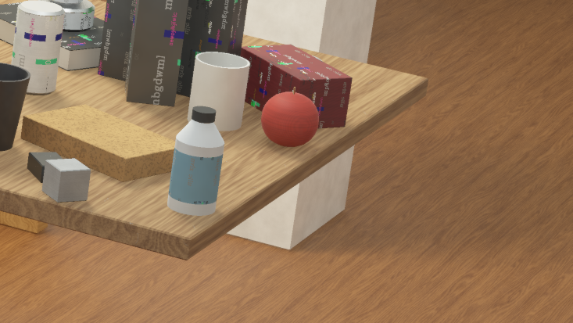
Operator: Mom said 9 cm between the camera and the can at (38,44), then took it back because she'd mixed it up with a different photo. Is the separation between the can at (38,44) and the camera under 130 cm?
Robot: No.
